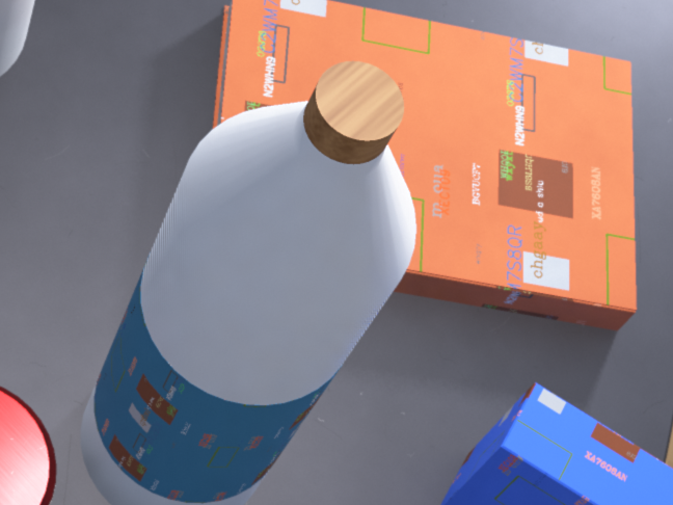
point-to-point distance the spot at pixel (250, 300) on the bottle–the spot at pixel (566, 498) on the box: 23.3cm
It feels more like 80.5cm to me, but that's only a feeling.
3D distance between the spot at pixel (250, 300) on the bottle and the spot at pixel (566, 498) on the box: 23.3cm
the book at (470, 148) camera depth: 97.7cm
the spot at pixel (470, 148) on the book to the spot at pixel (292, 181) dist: 34.9cm
